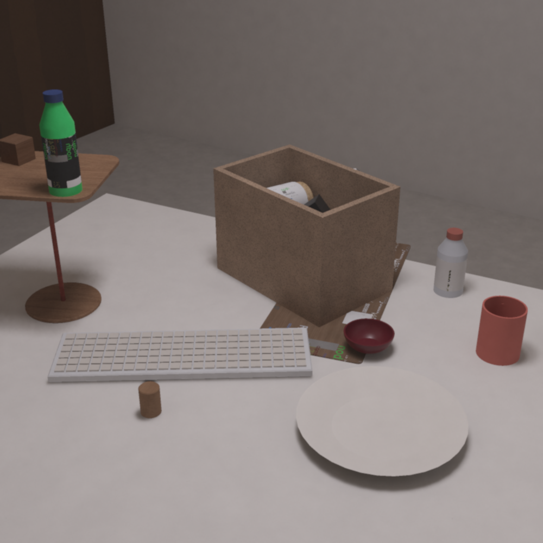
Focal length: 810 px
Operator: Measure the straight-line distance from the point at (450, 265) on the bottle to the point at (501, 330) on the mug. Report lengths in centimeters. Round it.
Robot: ~23 cm
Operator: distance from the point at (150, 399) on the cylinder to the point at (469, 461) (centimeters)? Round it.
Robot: Around 48 cm.
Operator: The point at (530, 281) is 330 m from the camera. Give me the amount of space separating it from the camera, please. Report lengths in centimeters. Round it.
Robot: About 328 cm, going by the photo. Is 330 m a typo?
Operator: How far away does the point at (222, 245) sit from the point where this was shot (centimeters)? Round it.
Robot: Roughly 162 cm.
